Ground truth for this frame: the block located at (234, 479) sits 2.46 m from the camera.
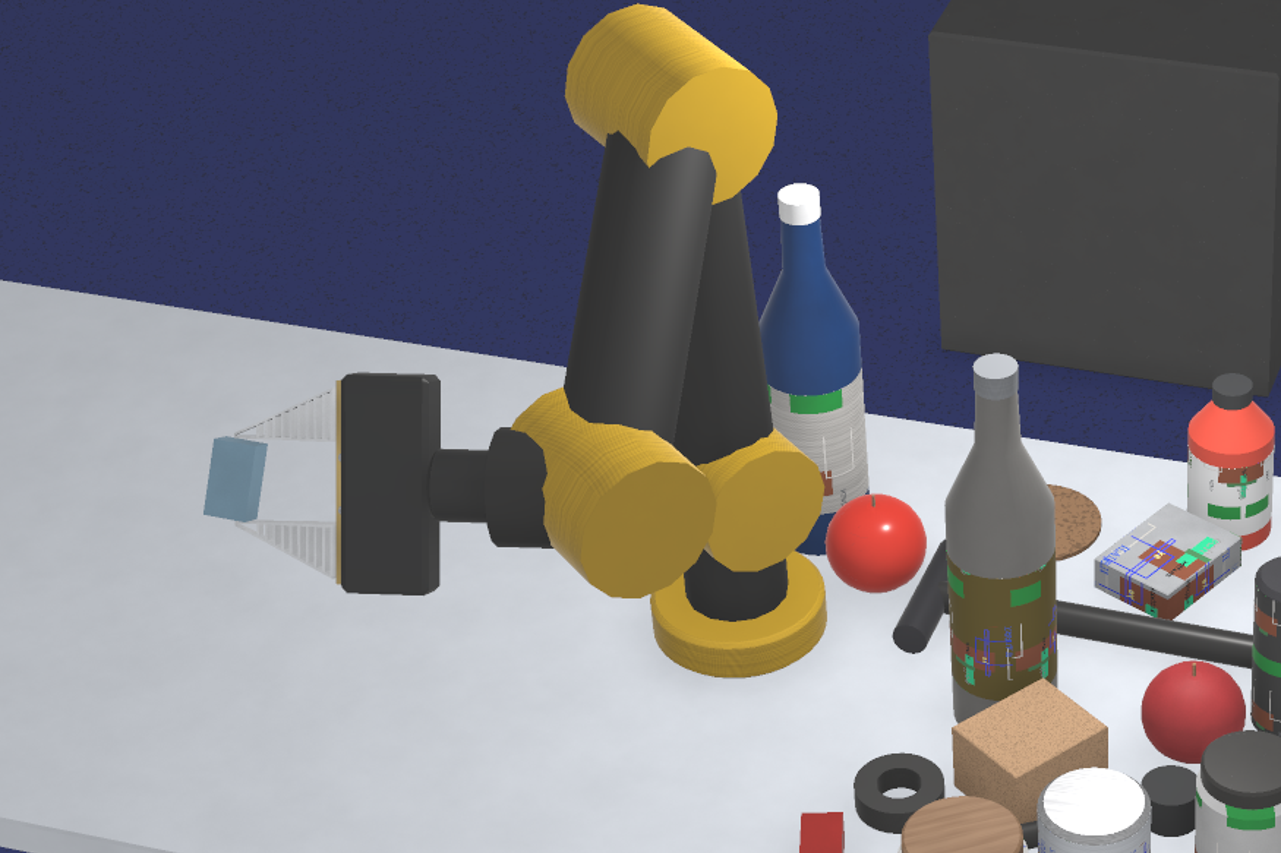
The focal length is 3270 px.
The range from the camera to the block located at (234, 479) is 2.46 m.
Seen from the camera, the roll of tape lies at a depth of 2.69 m.
